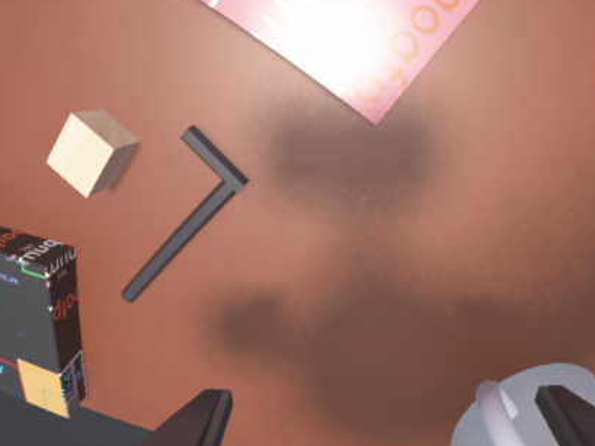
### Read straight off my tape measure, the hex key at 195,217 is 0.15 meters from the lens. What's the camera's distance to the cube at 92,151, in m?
0.13 meters

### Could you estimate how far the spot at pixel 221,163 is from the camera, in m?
0.14 meters

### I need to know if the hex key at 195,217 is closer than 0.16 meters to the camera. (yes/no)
Yes

